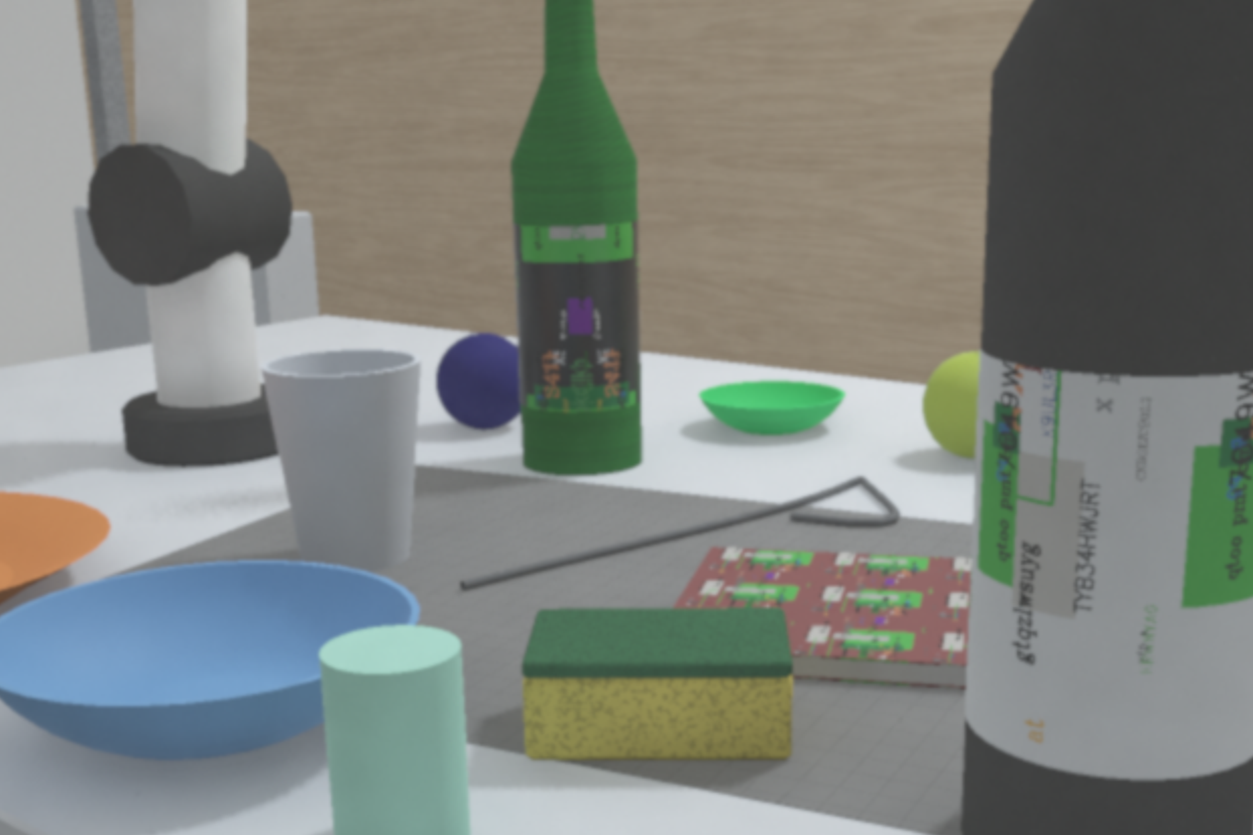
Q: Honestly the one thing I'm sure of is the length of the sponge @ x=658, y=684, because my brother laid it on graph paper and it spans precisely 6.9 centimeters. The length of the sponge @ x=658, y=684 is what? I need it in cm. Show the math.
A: Actual size = 6.9 cm (your figure)
Answer: 6.9 cm
